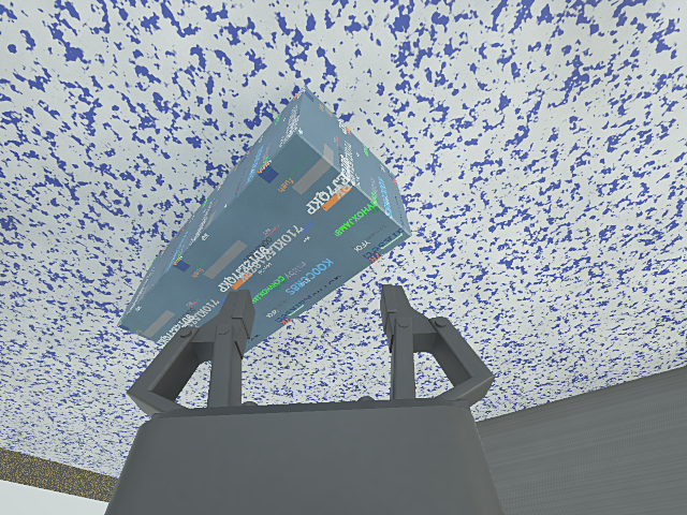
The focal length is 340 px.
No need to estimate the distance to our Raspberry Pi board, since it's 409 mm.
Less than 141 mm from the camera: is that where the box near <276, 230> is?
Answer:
Nope
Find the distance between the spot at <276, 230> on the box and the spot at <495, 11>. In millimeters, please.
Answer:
The vector from the spot at <276, 230> on the box to the spot at <495, 11> has a length of 156 mm.
